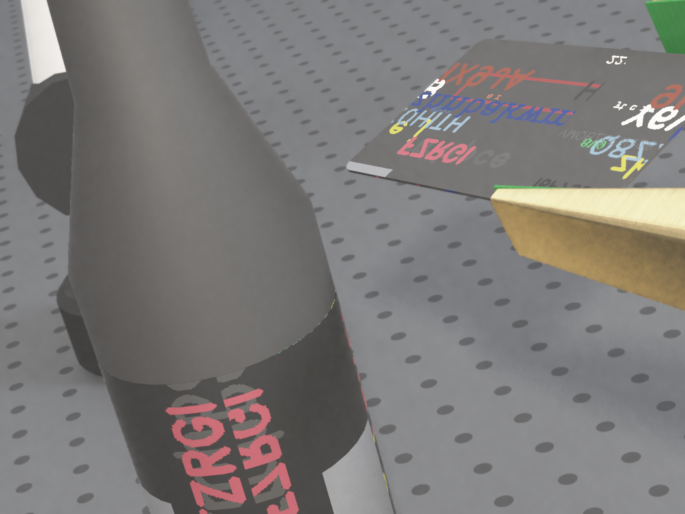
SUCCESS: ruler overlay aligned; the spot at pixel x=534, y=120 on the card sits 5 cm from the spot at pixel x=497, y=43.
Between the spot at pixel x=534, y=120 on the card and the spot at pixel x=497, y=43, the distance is 5 cm.
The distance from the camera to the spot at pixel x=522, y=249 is 36 cm.
